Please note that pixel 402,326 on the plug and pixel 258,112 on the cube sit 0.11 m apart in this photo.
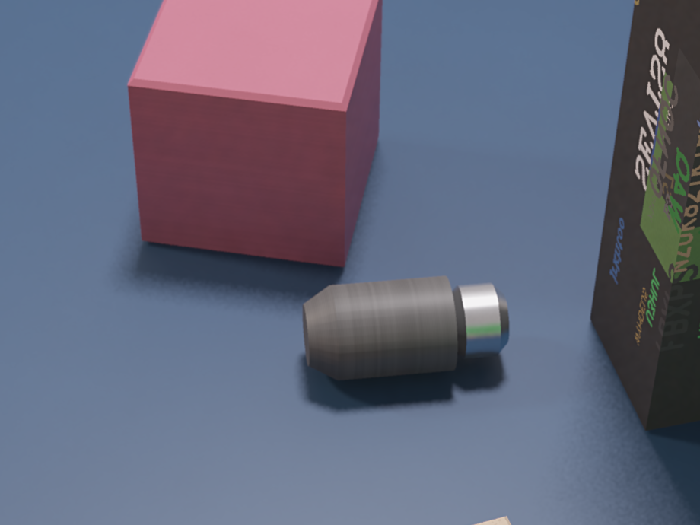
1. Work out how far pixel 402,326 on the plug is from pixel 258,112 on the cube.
0.11 m, going by the figure you gave.
